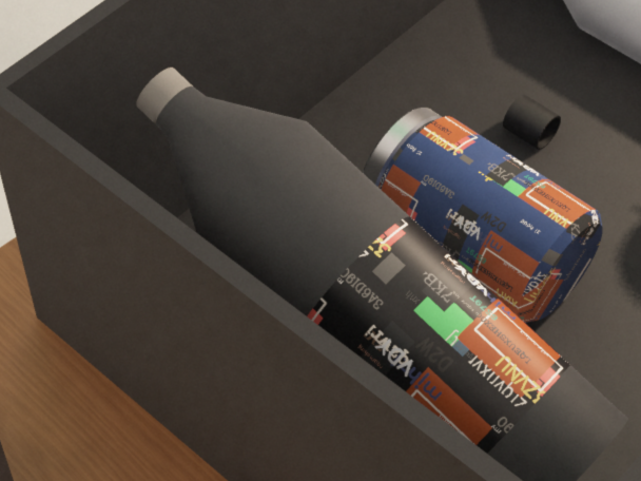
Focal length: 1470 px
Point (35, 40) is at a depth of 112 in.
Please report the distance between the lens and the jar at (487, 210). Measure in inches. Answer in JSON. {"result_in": 44}
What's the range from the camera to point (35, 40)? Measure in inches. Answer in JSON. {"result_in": 112}
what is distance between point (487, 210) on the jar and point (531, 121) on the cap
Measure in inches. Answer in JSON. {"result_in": 6.8}
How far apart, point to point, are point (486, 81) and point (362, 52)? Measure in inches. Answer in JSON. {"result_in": 4.5}
